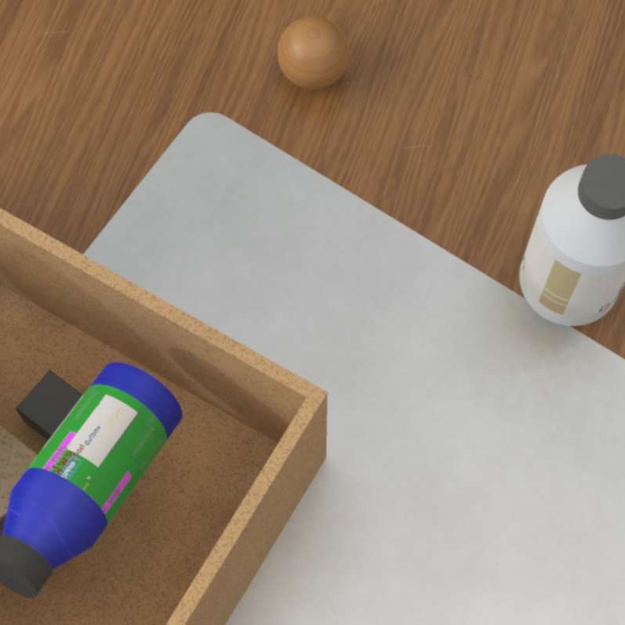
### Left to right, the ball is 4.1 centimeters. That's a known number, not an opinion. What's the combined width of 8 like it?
32.8 centimeters.

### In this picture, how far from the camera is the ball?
About 82.7 centimeters.

